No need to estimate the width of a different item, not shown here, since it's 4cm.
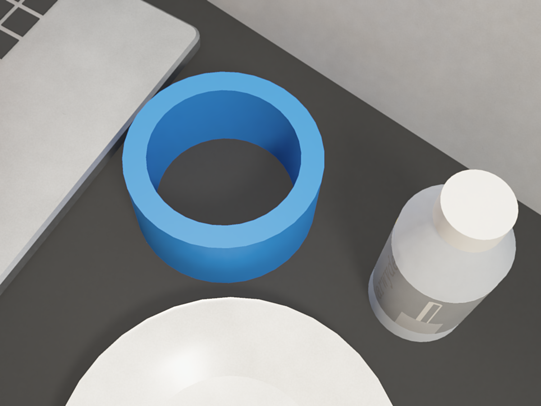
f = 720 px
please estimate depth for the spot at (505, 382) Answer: Somewhere near 36cm.
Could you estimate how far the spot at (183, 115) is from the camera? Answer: Around 37cm.
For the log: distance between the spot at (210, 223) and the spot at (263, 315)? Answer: About 7cm apart.
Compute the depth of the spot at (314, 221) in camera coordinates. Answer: The spot at (314, 221) sits about 39cm away.
